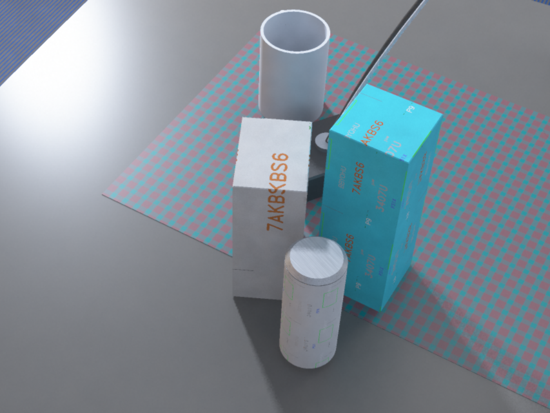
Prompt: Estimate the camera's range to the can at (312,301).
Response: 82.3 cm

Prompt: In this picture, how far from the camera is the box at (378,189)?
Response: 83.6 cm

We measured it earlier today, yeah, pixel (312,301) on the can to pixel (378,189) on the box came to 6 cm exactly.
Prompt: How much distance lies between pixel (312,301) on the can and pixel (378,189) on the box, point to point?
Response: 6 cm

